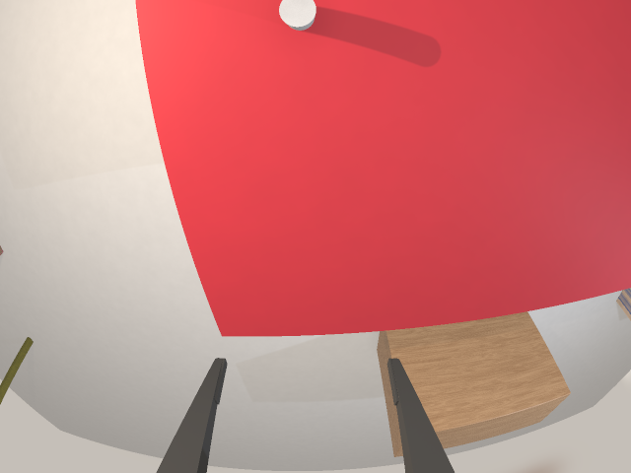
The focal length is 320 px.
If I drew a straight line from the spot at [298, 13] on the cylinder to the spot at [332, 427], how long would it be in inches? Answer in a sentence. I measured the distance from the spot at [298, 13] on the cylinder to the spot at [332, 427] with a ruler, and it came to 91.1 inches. It comes to 91.1 inches.
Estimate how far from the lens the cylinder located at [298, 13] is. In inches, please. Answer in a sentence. It's 7.1 inches away.
